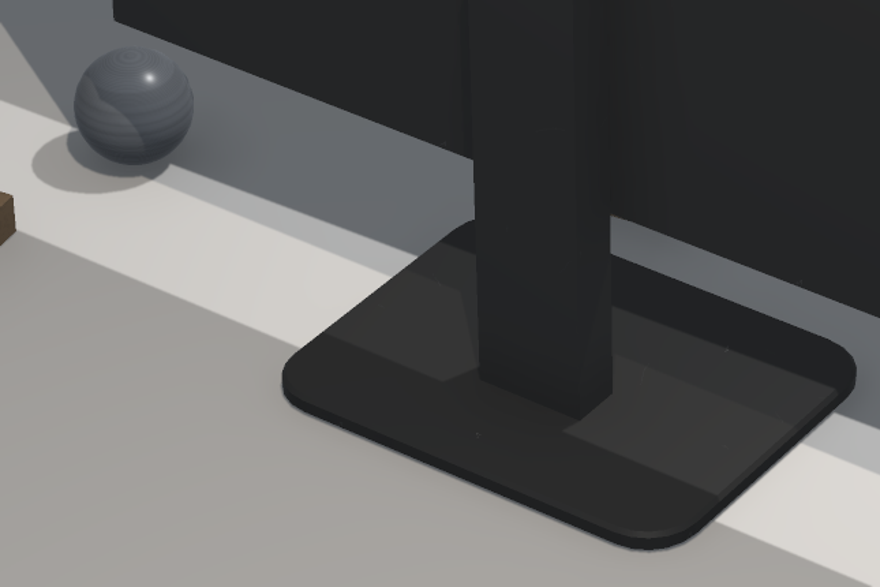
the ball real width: 0.06 metres
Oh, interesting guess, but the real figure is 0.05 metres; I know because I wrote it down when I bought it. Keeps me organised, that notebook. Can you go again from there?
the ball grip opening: 0.05 metres
